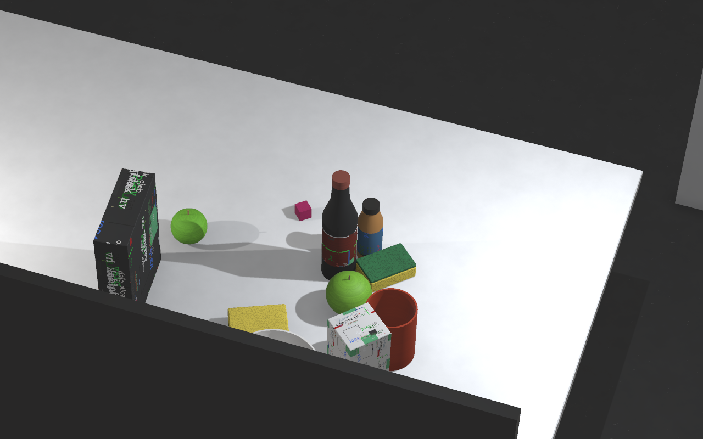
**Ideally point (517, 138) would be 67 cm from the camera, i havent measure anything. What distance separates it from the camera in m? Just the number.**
4.97

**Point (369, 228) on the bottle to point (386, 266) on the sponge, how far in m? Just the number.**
0.07

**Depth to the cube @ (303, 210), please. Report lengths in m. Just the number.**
3.44

